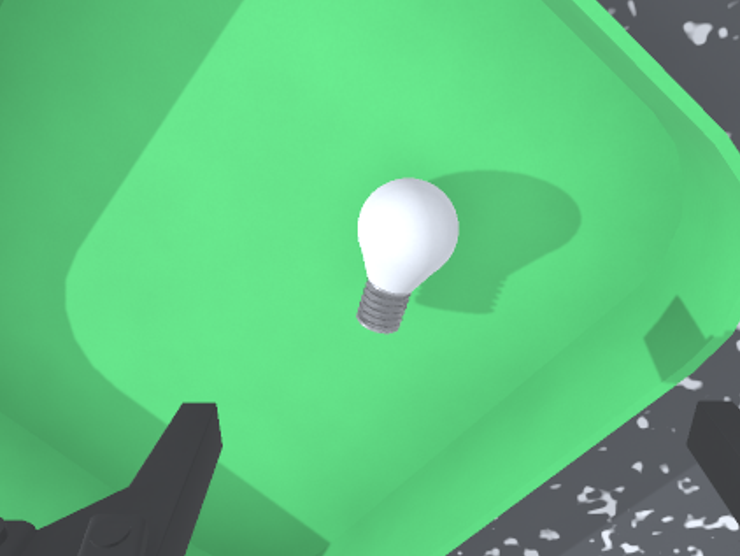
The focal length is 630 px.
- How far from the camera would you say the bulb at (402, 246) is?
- Around 5.5 inches.
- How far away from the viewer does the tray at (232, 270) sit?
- The tray at (232, 270) sits about 6.9 inches away.
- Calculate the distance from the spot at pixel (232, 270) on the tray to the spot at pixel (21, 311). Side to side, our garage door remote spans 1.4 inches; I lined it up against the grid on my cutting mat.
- About 2.7 inches apart.
